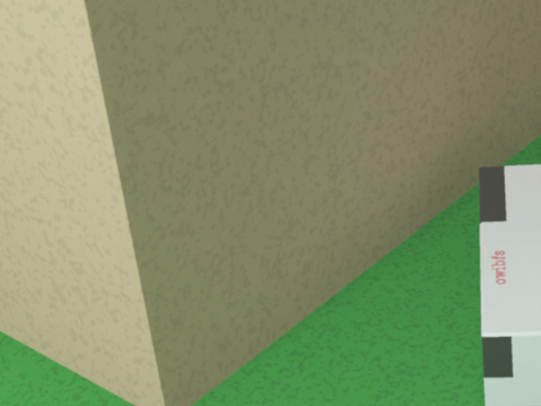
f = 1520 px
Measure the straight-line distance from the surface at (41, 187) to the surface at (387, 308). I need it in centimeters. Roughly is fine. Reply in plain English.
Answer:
My estimate is 13 cm.
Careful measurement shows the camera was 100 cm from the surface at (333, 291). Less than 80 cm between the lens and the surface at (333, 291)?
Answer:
No
